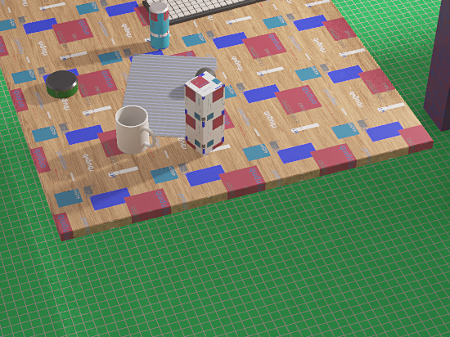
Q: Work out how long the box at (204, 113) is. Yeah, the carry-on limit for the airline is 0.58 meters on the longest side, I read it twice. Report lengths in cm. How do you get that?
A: Distance ≈ 288.8 cm
Endpoints: (204, 72), (204, 154)
Apparent size = 154 - 72 = 82 px
Focal length ≈ 1160 px
Real size = distance × apparent size / focal length = 288.8 × 82 / 1160 = 20.4 cm
